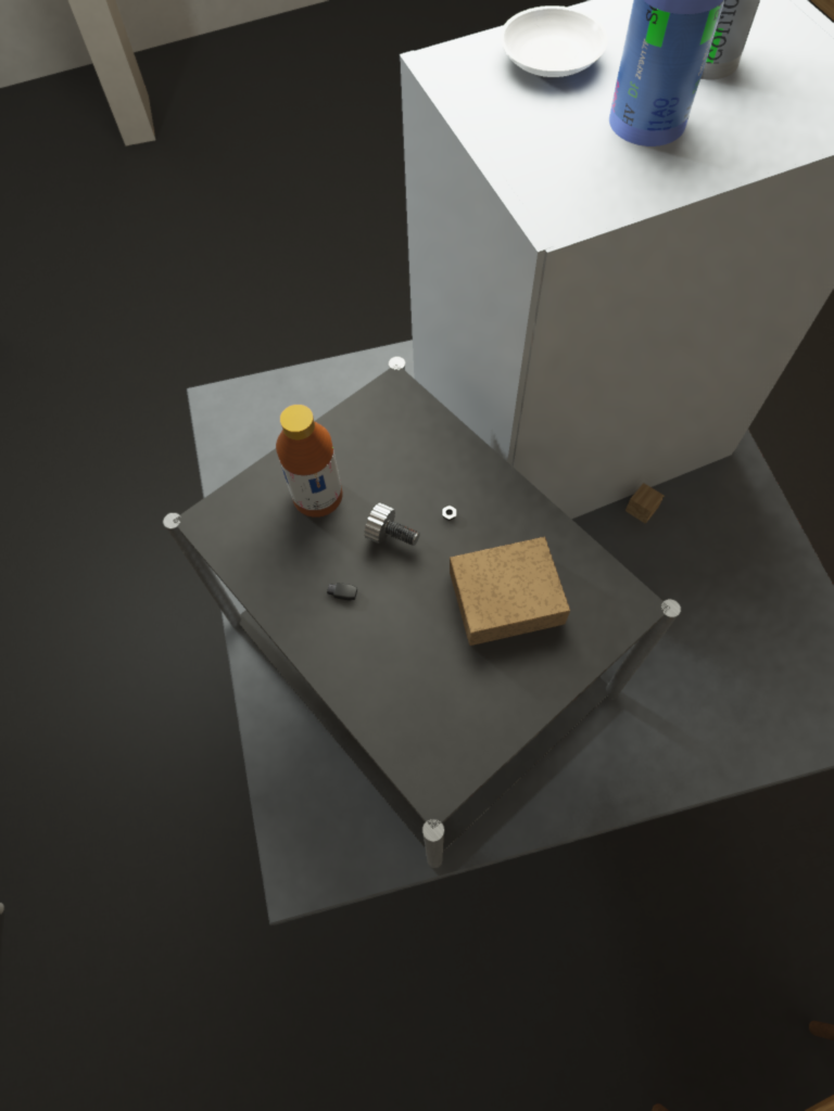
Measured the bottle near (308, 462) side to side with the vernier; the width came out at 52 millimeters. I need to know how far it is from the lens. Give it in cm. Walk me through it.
Physical size ≈ 5.2 cm (your figure)
Opposite edges: (282, 469), (333, 451)
Size in pixels = √((333 - 282)² + (469 - 451)²) = 54 px
Focal length ≈ 770 px
Distance = focal length × physical size / size in pixels = 770 × 5.2 / 54 = 74.1 cm
